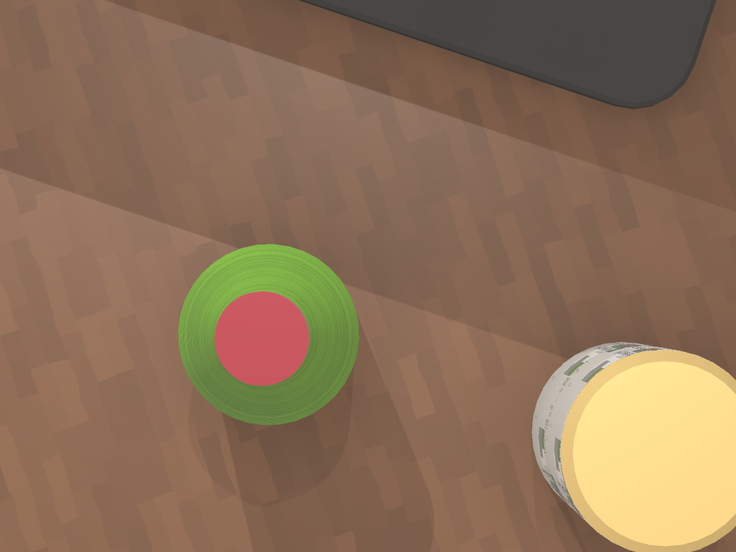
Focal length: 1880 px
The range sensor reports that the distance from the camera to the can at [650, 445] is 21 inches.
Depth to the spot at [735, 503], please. Roughly 21 inches.
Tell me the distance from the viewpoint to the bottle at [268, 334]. Roughly 18.6 inches.
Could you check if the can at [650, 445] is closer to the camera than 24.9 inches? Yes.
